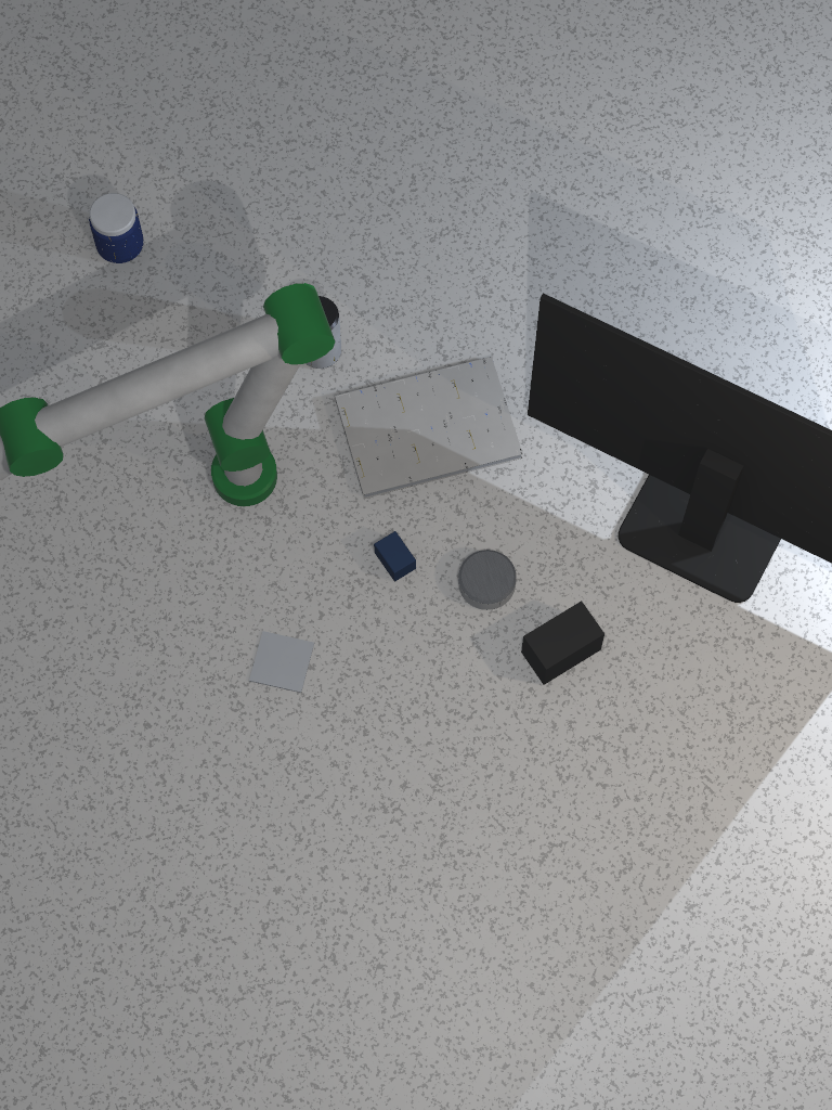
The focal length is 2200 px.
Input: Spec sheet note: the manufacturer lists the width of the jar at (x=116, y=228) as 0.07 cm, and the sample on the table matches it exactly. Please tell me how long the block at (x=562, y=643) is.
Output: 0.12 meters
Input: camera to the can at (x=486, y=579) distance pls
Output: 3.23 meters
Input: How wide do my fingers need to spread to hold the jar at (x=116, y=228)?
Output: 0.07 cm can't be right. It looks like about 0.07 meters.
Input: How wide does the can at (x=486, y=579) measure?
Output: 0.08 meters
